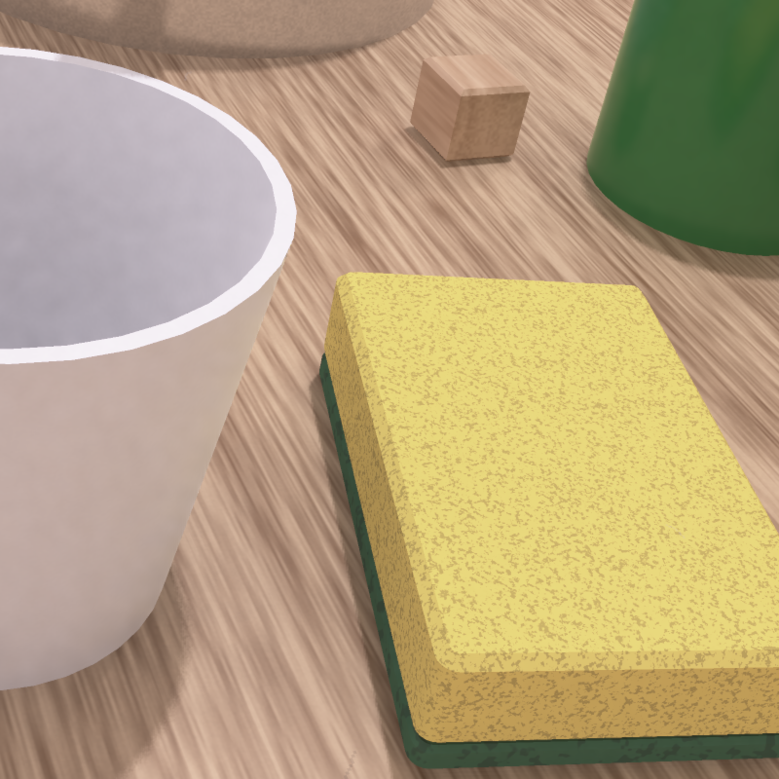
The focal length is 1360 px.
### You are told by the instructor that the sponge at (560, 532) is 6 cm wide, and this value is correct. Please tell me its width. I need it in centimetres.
6 cm

